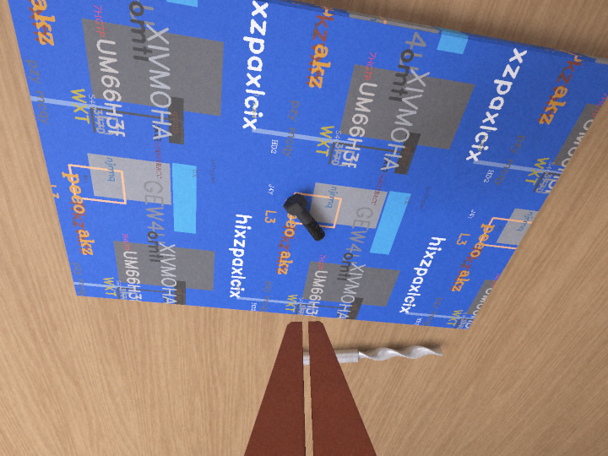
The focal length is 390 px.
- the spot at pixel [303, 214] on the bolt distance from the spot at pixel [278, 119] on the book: 0.043m
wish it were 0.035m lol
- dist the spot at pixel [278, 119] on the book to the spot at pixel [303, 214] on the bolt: 0.043m
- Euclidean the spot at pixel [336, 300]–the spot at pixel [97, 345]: 0.161m
